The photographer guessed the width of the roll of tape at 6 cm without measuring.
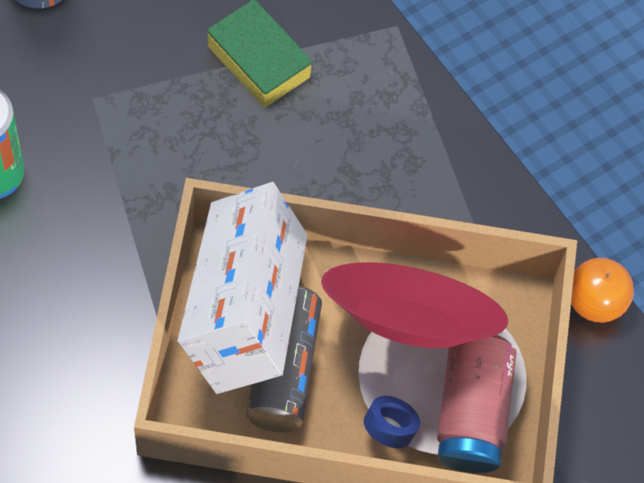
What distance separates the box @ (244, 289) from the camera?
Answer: 159 cm
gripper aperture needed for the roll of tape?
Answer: 5 cm
